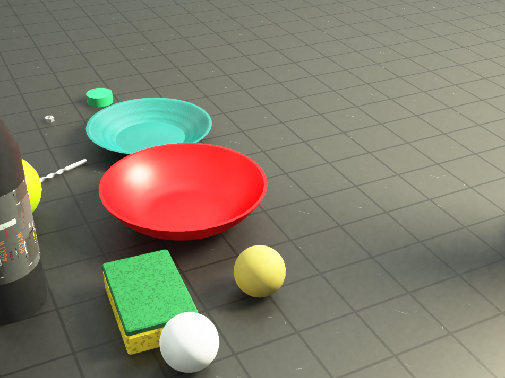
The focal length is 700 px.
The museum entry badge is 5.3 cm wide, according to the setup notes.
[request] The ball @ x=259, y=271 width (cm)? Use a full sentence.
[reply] Edge to edge, the ball @ x=259, y=271 spans 4.1 cm.
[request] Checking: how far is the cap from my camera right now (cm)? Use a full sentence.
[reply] Seen from the camera, the cap lies at a depth of 87.2 cm.
